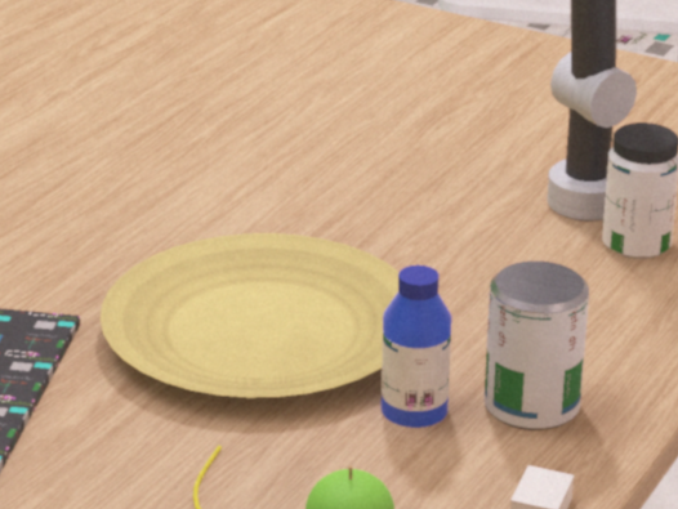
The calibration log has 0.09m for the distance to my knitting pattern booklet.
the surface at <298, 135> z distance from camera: 1.92m.
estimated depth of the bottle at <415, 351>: 1.44m.
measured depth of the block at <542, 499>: 1.36m.
